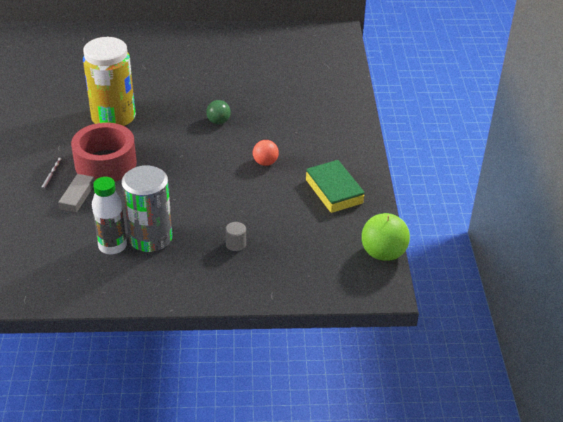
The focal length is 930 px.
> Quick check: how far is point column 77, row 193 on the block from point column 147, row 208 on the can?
0.19 meters.
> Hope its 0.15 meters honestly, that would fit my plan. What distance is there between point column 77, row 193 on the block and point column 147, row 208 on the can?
0.19 meters.
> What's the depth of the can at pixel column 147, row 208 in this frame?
1.34 meters.
